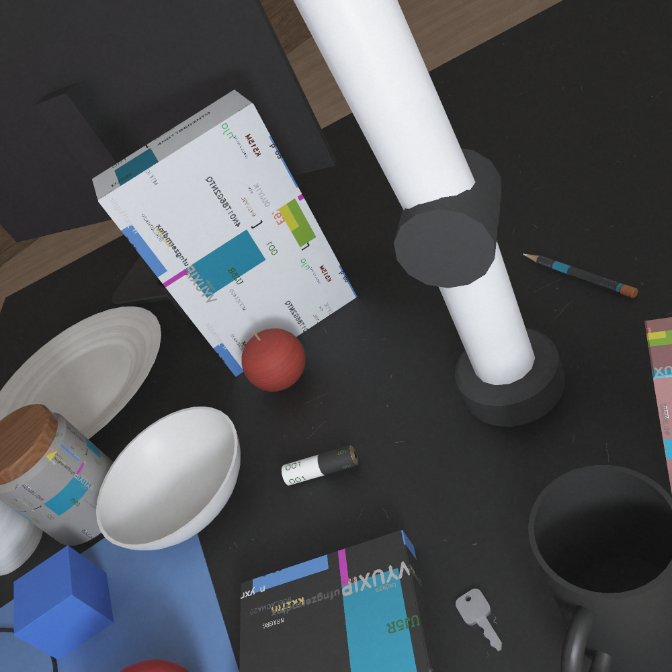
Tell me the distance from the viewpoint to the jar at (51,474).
57.4 centimetres

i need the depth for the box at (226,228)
62.3 centimetres

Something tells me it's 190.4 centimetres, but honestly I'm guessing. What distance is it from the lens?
62.3 centimetres

